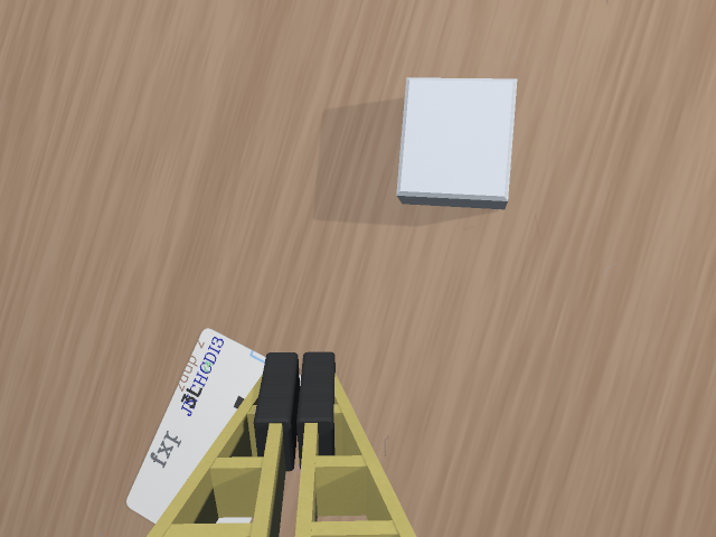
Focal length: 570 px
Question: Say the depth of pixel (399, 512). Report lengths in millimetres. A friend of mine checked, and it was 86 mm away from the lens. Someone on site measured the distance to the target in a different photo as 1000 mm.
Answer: 86 mm

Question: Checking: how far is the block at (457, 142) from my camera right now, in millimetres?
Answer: 205 mm

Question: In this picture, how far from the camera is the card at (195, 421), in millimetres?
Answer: 239 mm

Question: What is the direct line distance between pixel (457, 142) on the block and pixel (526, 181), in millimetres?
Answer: 35 mm

